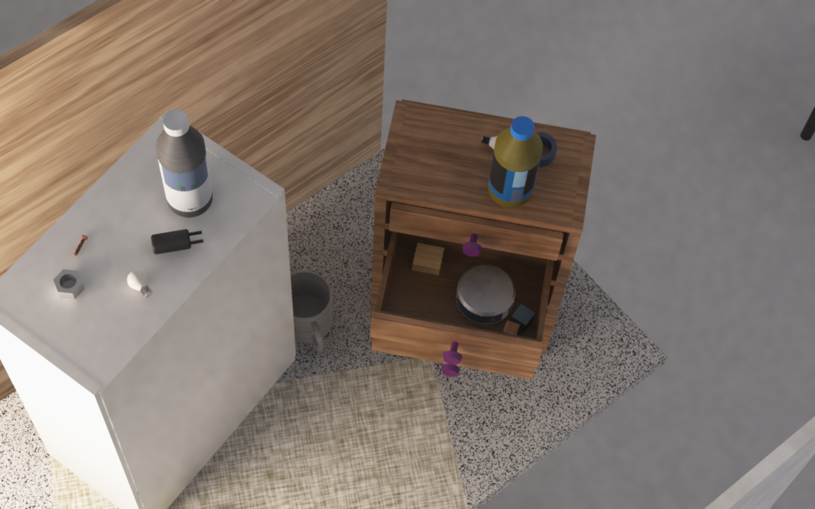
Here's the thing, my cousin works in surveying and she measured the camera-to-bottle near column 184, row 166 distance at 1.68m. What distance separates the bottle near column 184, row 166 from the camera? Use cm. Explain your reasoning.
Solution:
Depth ≈ 168.0 cm (given)
So the depth is 168.0 cm.
